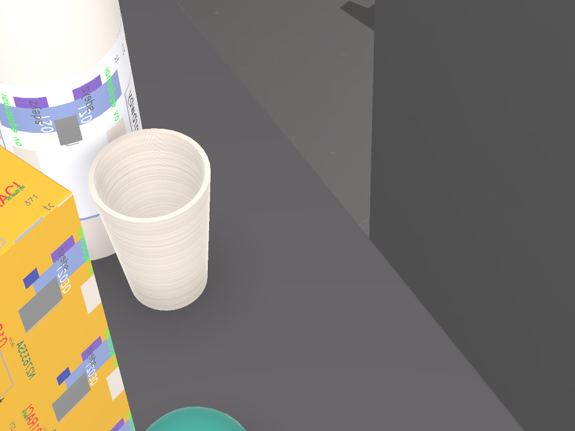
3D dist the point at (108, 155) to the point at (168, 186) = 4.9 cm
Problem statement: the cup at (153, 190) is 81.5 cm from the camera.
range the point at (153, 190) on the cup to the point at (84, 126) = 7.5 cm
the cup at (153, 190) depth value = 81.5 cm
